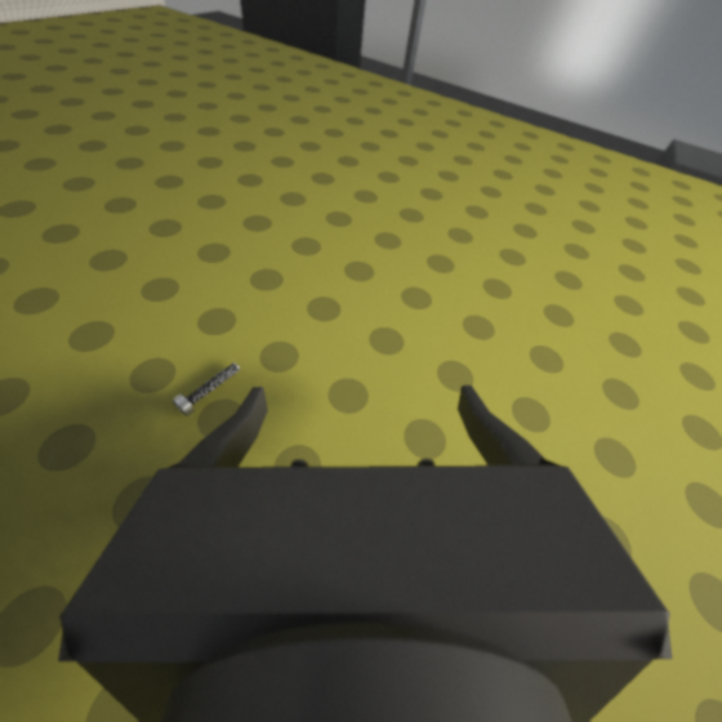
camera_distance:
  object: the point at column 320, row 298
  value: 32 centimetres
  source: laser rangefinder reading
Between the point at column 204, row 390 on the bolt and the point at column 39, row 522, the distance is 11.3 centimetres.
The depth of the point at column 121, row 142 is 44.6 centimetres.
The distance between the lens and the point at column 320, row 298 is 32 centimetres.
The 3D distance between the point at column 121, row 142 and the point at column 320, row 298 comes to 38.4 centimetres.
